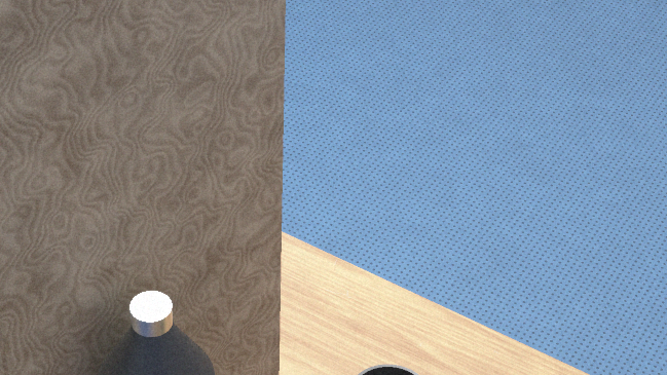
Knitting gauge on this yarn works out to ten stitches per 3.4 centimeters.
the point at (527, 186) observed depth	252.1 centimeters
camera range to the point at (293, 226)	242.5 centimeters
